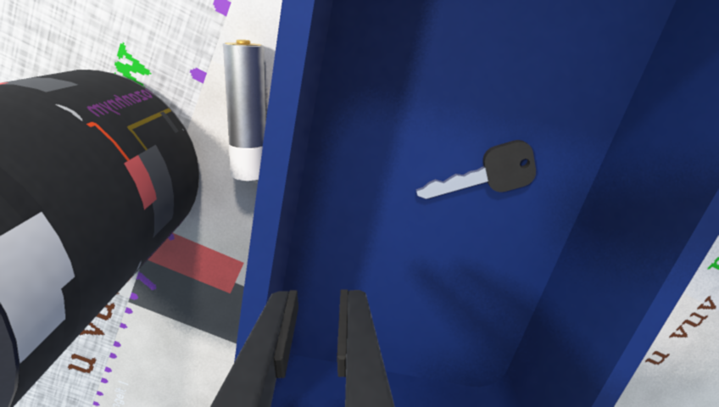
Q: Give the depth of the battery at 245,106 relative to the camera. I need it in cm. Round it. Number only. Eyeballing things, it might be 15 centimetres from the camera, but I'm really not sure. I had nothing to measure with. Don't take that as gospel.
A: 16
